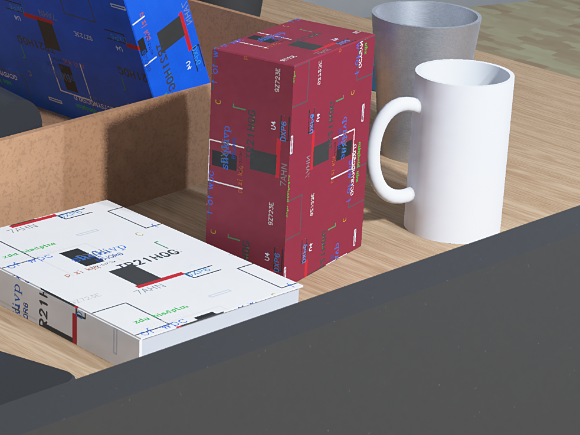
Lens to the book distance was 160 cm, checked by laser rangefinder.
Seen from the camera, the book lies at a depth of 160 cm.
